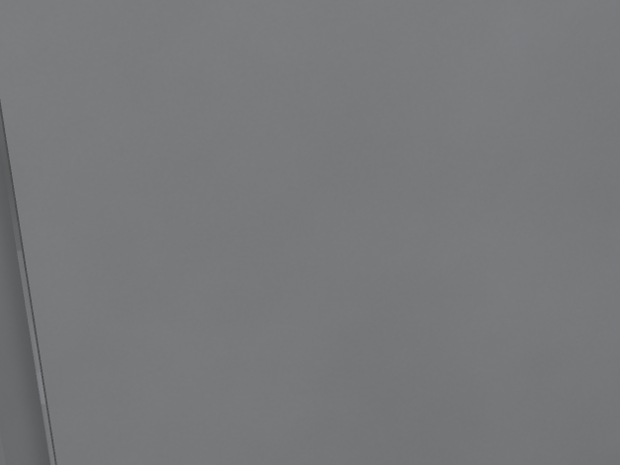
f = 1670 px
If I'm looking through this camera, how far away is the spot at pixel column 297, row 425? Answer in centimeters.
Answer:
37.7 cm
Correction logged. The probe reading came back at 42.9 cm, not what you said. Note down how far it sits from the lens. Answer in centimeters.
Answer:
42.9 cm
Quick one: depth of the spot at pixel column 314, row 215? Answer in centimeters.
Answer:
40.3 cm
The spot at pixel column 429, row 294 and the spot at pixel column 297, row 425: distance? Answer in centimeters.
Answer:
4.8 cm
